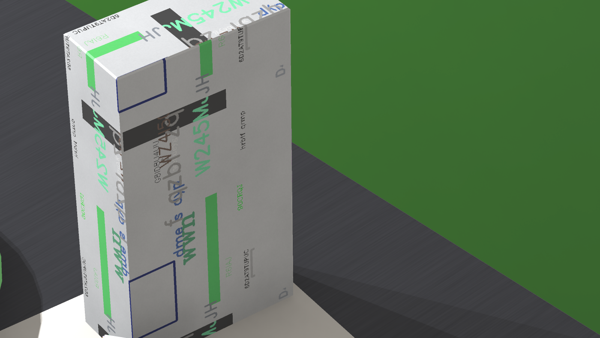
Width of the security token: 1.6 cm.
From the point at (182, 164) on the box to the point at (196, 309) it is 8.8 cm.
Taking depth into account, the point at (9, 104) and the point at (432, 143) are 24.1 cm apart.
